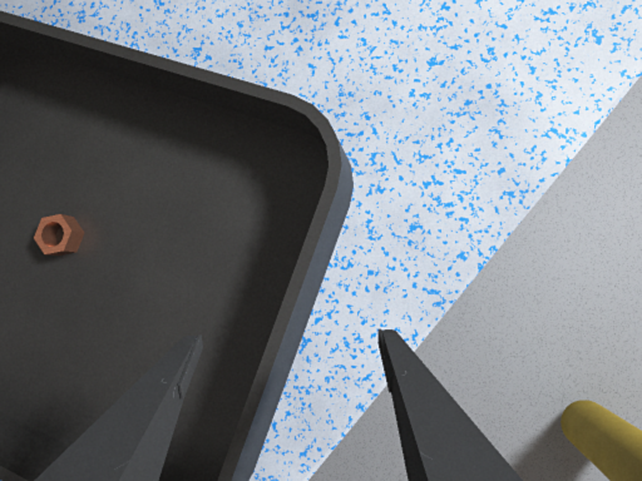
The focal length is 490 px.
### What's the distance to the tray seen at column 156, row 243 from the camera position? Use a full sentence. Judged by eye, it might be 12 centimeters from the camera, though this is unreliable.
The camera is separated from the tray seen at column 156, row 243 by 24.9 centimeters.

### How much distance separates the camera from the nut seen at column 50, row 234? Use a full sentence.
The nut seen at column 50, row 234 sits 25.7 centimeters from the camera.

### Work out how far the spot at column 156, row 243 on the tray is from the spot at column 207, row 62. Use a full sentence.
Taking depth into account, the spot at column 156, row 243 on the tray and the spot at column 207, row 62 are 10 centimeters apart.

